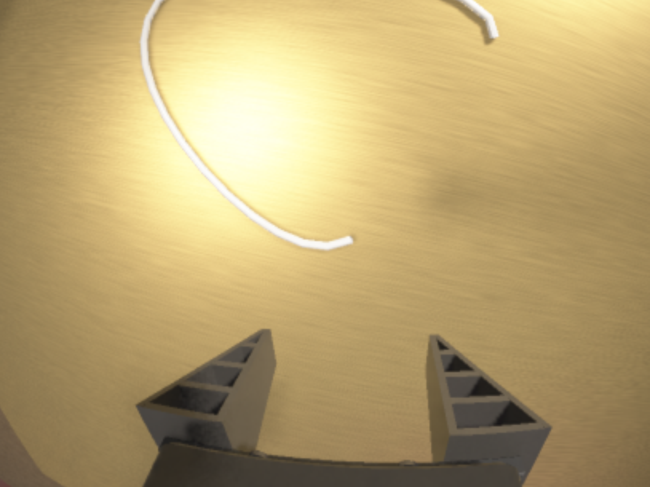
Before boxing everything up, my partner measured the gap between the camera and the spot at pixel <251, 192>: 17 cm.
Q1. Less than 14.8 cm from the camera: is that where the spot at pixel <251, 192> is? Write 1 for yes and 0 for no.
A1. 0

